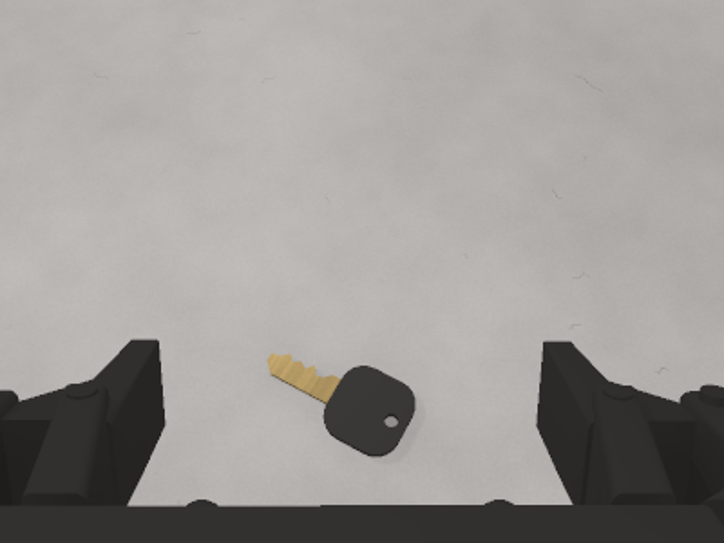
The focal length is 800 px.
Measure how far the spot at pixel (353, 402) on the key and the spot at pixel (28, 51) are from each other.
19 cm
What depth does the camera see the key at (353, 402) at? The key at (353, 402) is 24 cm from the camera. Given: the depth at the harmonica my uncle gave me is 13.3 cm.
24 cm
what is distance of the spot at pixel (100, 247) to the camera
27.1 cm
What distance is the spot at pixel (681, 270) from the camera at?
26.3 cm
